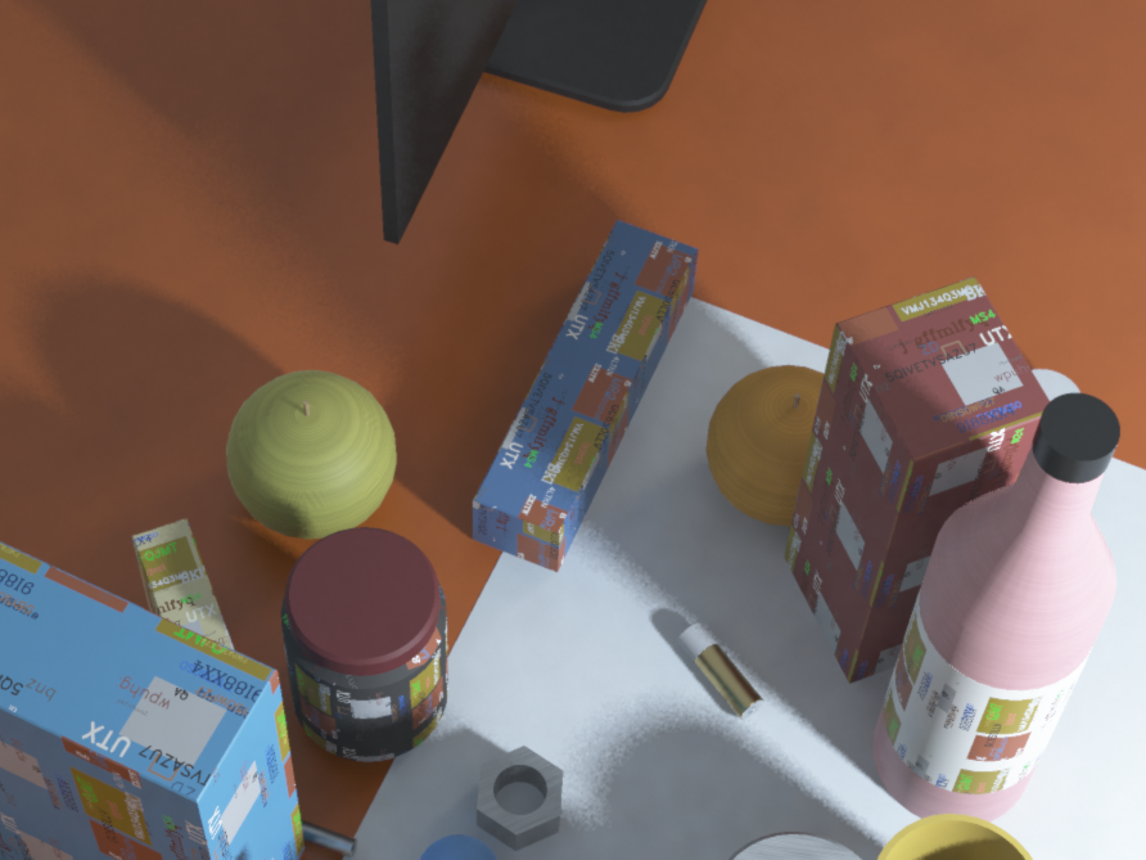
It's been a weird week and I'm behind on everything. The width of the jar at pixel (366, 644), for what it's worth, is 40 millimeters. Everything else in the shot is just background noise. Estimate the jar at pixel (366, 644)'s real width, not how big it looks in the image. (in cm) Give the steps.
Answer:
True span = 4.0 cm, as given
No estimate is needed, so the answer is 4.0 cm.
